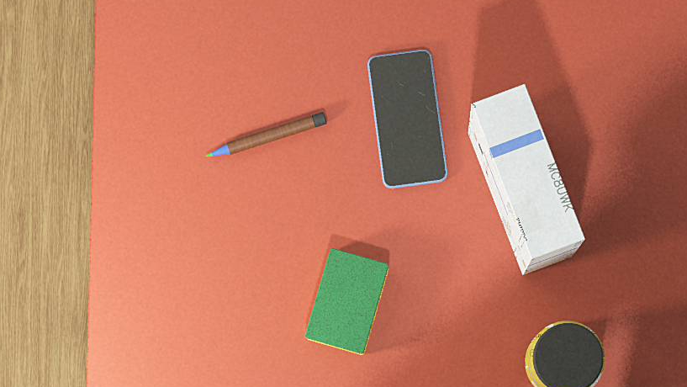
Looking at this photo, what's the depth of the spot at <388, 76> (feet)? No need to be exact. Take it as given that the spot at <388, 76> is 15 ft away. According to the information above, 15 ft.
